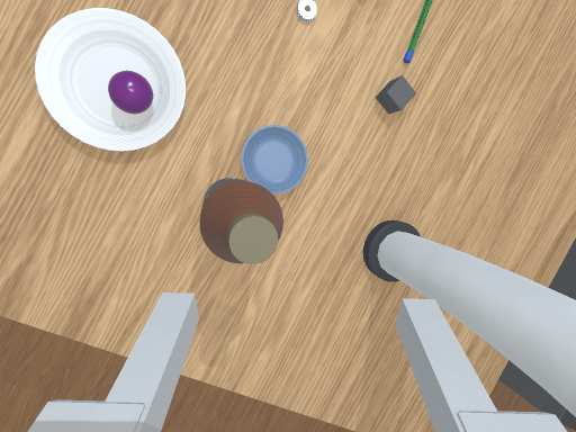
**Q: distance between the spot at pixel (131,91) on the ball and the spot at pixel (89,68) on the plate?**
73 millimetres

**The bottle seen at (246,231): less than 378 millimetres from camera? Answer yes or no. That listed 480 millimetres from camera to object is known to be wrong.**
yes

